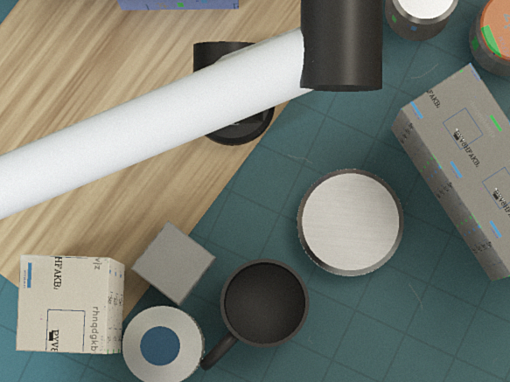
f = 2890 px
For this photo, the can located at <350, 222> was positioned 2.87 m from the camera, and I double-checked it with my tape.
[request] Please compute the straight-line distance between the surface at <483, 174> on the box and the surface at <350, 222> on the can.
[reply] ~0.24 m
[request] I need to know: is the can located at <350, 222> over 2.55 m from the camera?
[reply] yes
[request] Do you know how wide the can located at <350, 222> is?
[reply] ~0.11 m
